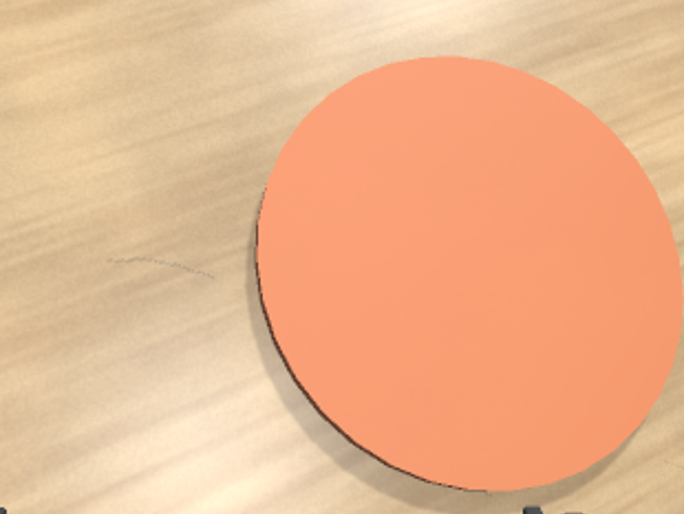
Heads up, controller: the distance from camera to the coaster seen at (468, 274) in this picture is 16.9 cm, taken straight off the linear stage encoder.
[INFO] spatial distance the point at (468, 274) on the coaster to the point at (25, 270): 9.2 cm
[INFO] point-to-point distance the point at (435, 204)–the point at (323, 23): 5.2 cm
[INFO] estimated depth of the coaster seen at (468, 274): 16.9 cm
